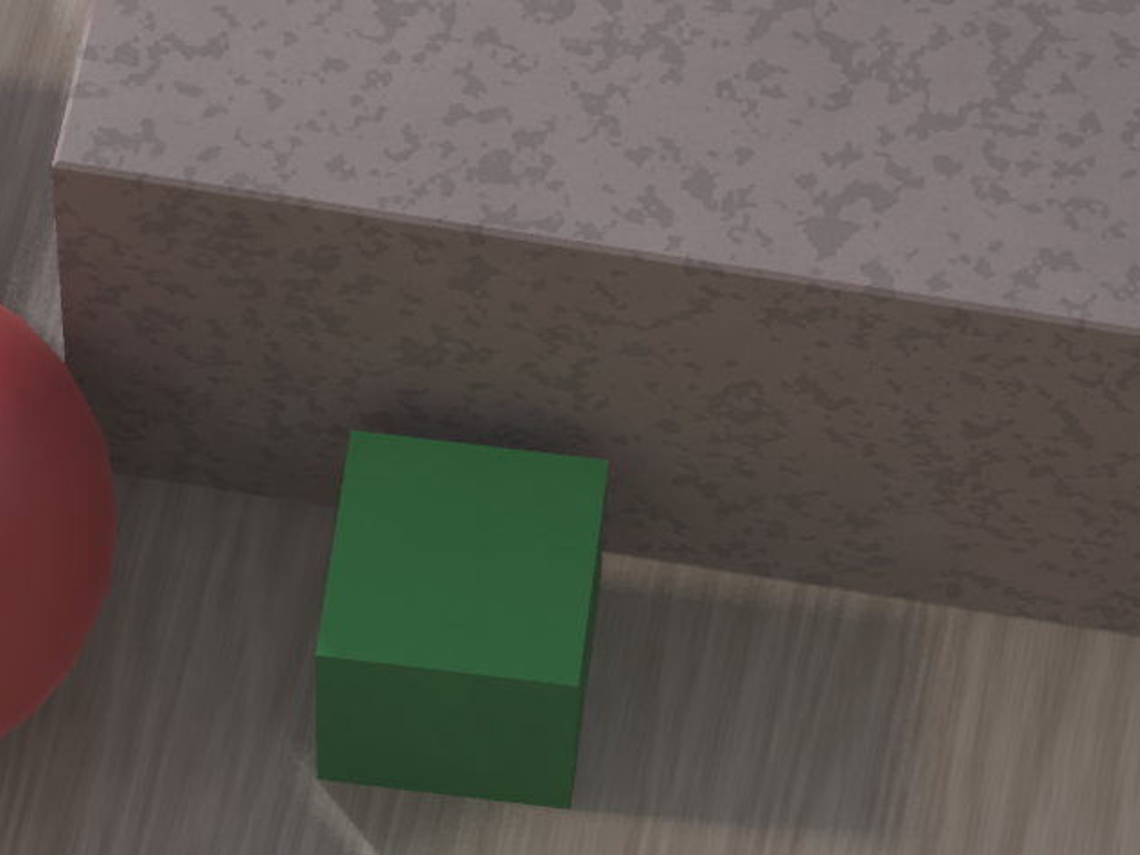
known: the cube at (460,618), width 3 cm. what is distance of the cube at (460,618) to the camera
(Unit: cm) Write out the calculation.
Physical size = 3.0 cm, as given
Opposite edges: (325, 603), (593, 635)
Size in pixels = √((593 − 325)² + (635 − 603)²) = 270 px
Focal length ≈ 6780 px
Depth = focal length × physical size / size in pixels = 6780 × 3.0 / 270 = 75.3 cm
